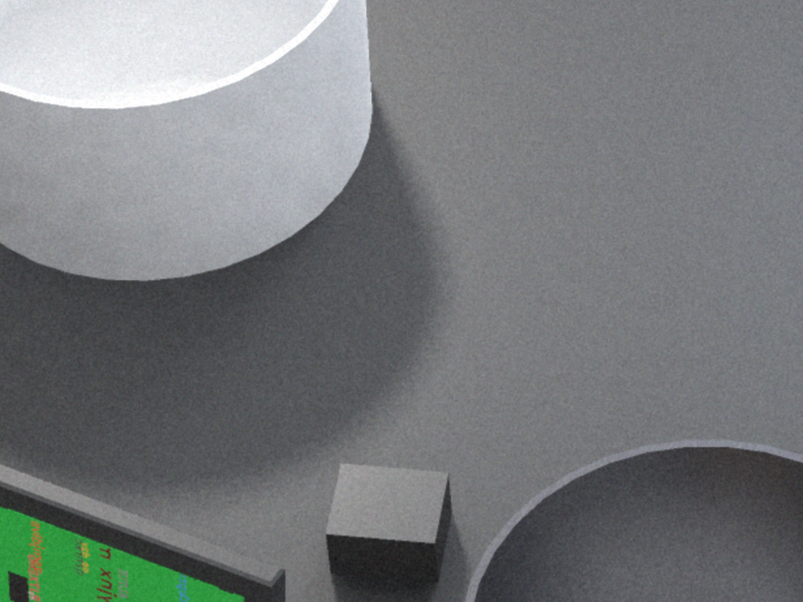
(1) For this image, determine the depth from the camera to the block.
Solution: 1.37 m
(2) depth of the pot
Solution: 1.57 m
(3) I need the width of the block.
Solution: 0.04 m
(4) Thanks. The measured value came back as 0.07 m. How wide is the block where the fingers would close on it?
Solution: 0.07 m
